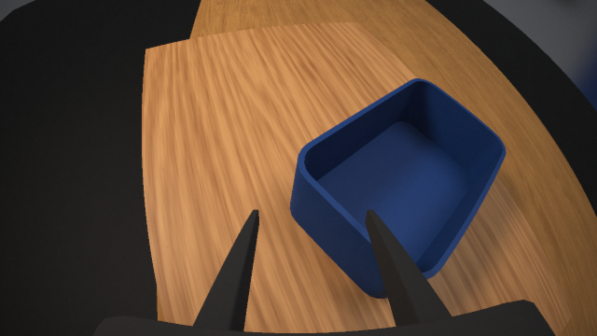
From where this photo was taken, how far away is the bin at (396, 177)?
Somewhere near 23.2 cm.
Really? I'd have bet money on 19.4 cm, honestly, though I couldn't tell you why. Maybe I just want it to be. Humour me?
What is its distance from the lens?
Depth: 23.2 cm.
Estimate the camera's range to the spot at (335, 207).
Depth: 14.7 cm.
